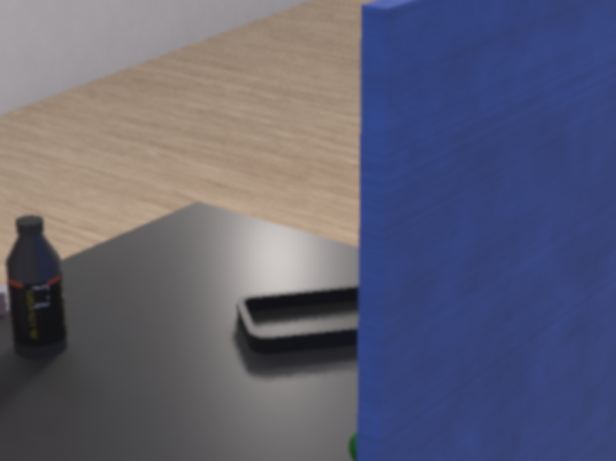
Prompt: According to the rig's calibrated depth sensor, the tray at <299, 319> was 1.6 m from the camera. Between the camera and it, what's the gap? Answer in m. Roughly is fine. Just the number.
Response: 1.6

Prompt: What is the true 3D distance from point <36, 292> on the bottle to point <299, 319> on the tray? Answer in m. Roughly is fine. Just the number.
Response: 0.3

